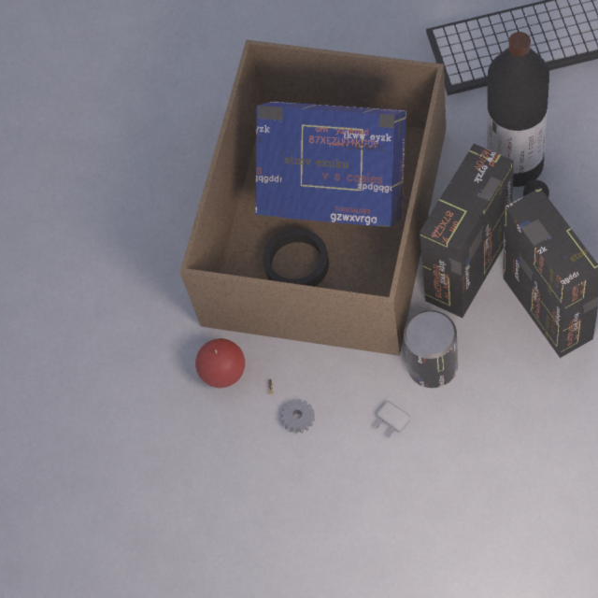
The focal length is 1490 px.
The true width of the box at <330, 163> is 21 centimeters.
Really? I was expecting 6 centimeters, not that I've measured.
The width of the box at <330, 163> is 21 centimeters.
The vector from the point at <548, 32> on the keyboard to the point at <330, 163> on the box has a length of 50 centimeters.
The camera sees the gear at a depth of 212 centimeters.
